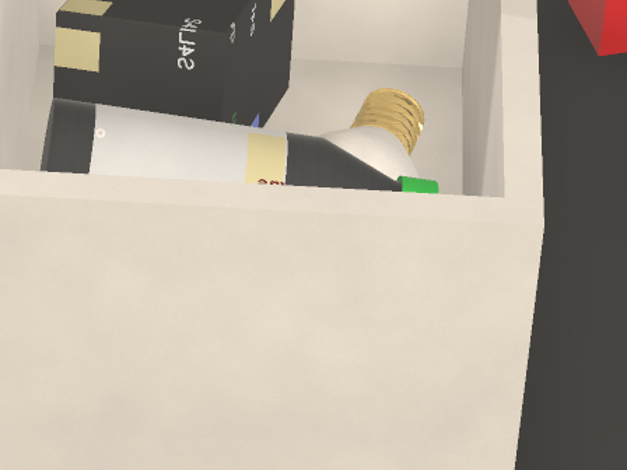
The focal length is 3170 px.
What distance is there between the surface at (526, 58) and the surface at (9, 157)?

0.244 meters.

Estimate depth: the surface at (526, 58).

1.053 meters.

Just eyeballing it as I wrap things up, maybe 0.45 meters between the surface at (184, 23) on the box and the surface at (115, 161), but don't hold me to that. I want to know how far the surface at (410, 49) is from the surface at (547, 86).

0.059 meters.

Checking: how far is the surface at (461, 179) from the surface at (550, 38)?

0.106 meters.

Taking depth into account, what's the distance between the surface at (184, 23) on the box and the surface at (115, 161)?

0.073 meters.

